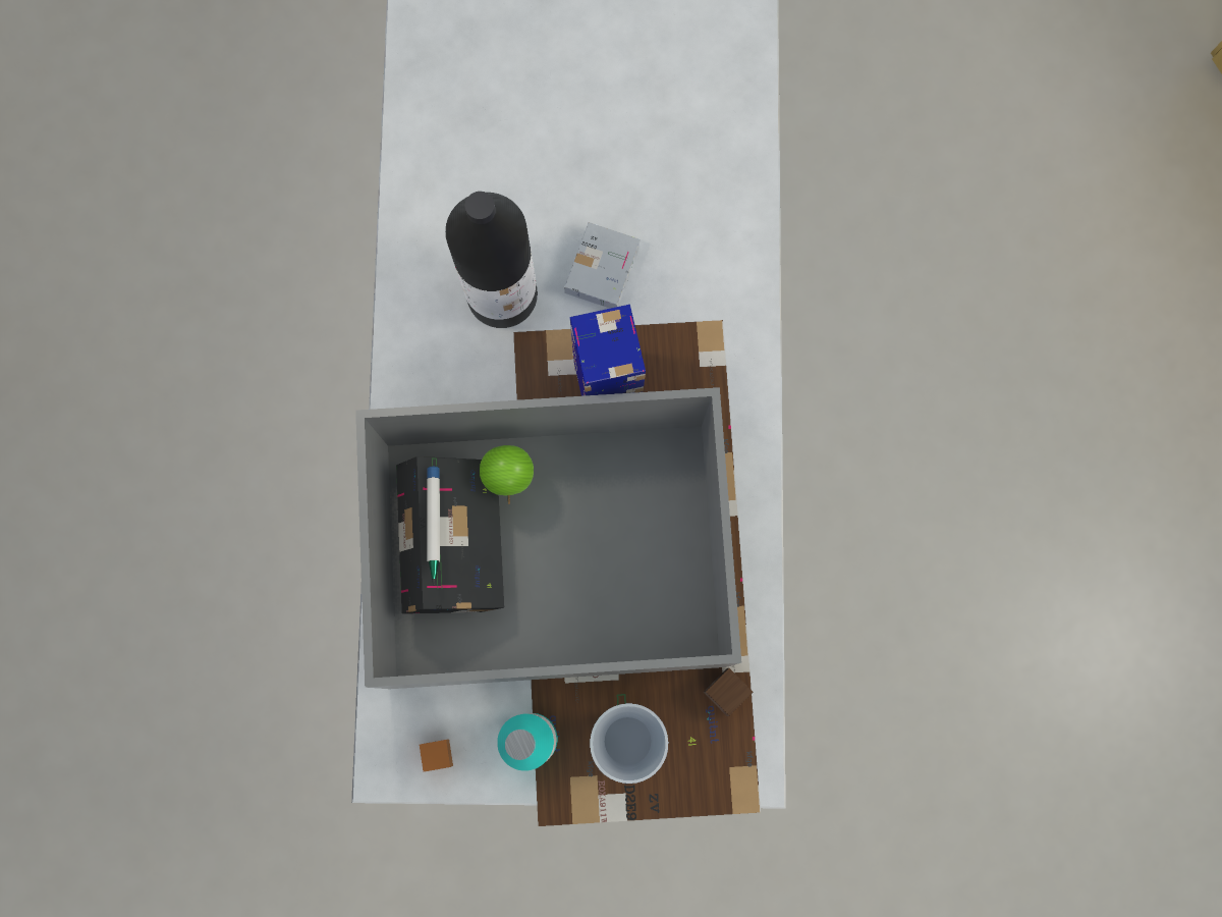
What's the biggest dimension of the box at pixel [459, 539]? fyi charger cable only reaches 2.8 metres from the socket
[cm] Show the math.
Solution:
Distance from the camera ≈ 158.3 cm
Endpoints: (447, 457), (453, 611)
Apparent size = √((453 - 447)² + (611 - 457)²) = 154 px
Focal length ≈ 1390 px
True size = distance from the camera × apparent size / focal length = 158.3 × 154 / 1390 = 17.5 cm
